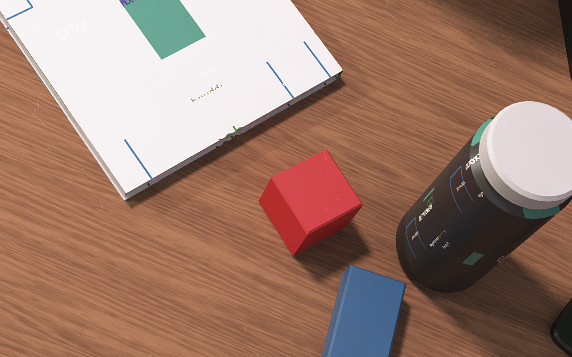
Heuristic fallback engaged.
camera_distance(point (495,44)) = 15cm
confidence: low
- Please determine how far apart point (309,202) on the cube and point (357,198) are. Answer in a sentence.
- The segment joining point (309,202) on the cube and point (357,198) has a length of 2.9cm.
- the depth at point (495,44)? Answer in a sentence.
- Point (495,44) is at a depth of 80.7cm.
